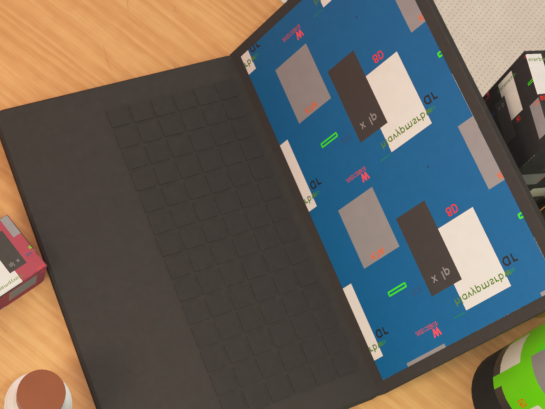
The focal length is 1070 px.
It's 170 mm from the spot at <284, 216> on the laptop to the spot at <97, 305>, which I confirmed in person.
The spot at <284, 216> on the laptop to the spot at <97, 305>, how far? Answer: 170 mm
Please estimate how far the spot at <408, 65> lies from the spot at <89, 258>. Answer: about 281 mm
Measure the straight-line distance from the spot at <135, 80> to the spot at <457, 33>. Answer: about 1406 mm
